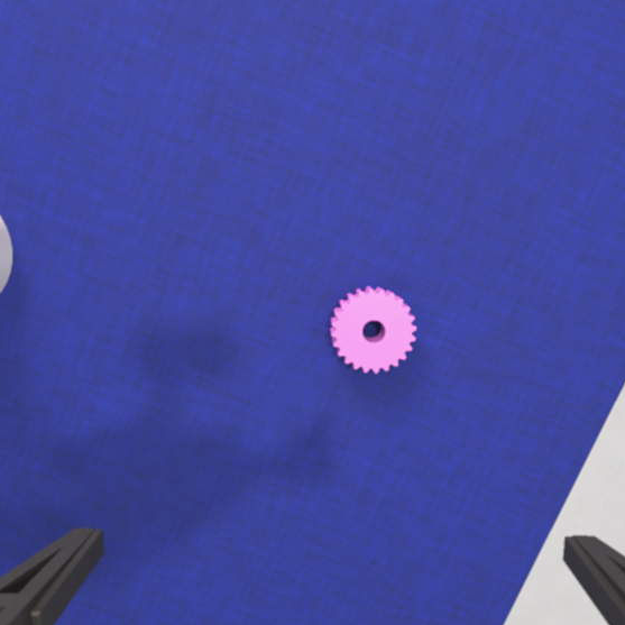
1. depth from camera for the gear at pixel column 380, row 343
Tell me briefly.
351 millimetres from the camera.
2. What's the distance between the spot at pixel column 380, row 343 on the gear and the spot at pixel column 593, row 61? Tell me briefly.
I get 231 millimetres.
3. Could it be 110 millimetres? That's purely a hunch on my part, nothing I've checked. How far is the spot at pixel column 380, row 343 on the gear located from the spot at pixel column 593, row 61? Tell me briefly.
Close to 231 millimetres.
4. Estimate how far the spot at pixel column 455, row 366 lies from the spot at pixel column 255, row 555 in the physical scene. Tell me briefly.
It's about 202 millimetres.
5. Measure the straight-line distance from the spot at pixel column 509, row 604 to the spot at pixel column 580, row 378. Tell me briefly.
It comes to 178 millimetres.
